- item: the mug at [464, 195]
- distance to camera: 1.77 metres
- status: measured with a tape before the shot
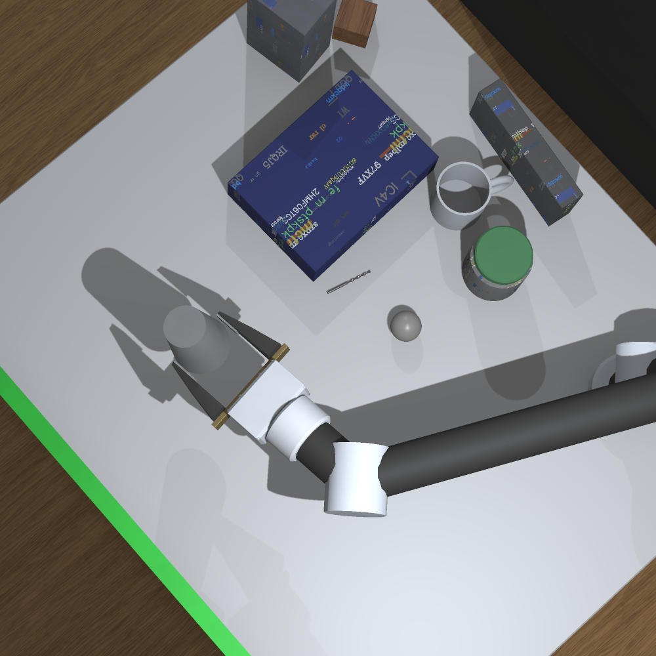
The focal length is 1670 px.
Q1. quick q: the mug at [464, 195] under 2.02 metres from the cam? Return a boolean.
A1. true

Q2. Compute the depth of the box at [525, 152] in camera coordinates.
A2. about 1.71 metres

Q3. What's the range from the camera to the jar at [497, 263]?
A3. about 1.67 metres

